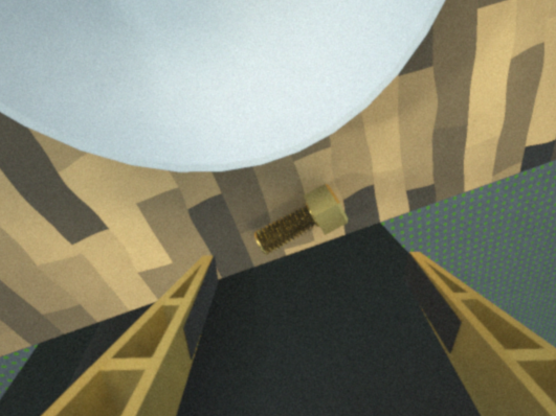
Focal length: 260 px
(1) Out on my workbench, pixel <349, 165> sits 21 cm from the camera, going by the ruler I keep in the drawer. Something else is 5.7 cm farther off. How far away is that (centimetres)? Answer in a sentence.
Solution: That would be 26.7 cm.
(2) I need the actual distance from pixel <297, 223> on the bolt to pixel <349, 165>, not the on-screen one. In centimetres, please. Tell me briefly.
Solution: 6.3 cm
